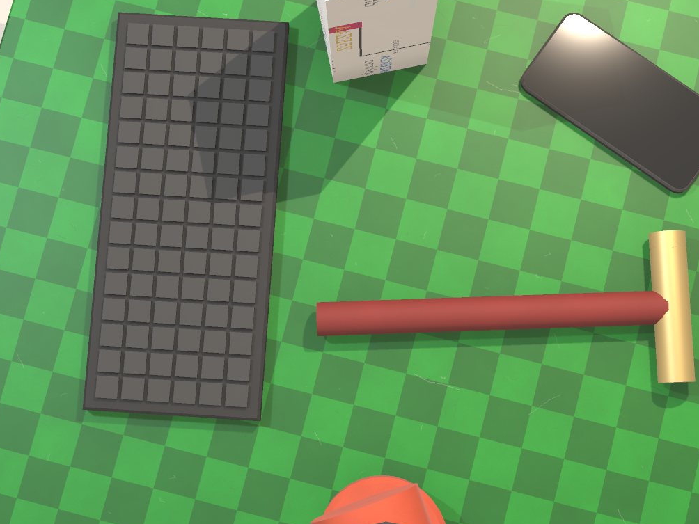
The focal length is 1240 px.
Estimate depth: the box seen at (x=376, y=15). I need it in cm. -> 80.3
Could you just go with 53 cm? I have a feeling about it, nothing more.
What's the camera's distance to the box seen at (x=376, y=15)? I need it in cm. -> 80.3
